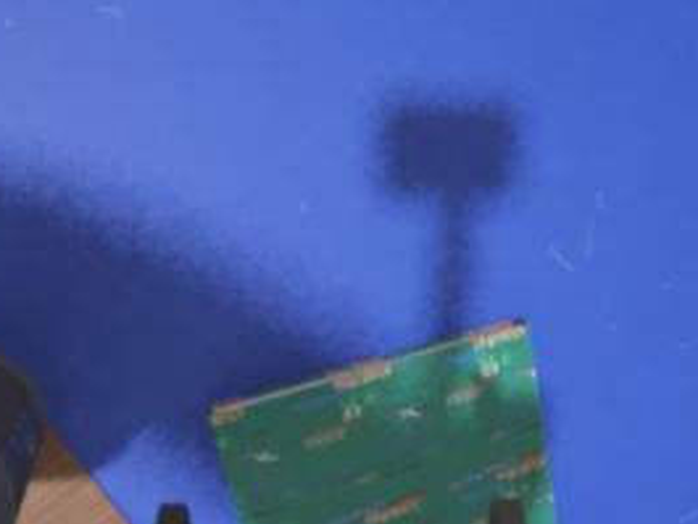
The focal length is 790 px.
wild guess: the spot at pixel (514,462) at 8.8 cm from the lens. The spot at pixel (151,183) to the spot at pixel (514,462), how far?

17 cm

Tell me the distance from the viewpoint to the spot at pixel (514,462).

29.1 cm

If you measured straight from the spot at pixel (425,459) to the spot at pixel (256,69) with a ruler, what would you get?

15.3 cm

